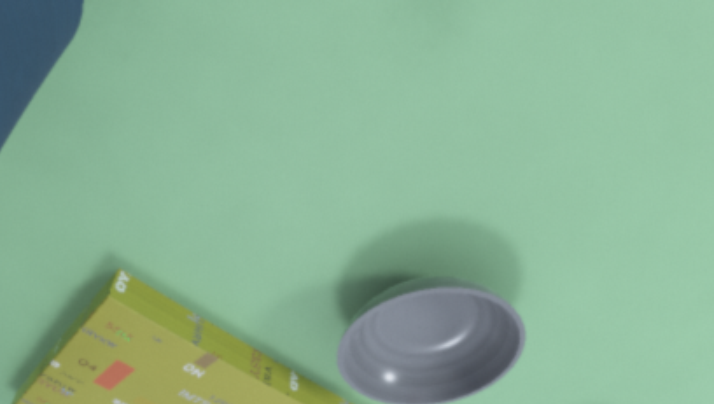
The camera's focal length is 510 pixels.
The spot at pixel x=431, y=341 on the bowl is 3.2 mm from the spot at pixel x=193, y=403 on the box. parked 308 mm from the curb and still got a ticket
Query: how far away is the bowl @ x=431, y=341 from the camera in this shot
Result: Around 268 mm.
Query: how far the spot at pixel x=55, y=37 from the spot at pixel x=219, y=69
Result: Around 62 mm.
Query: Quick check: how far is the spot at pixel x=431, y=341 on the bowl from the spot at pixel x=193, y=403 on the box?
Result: 3.2 mm can't be right. It looks like about 142 mm.
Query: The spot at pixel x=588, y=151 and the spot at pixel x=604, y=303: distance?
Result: Around 103 mm.
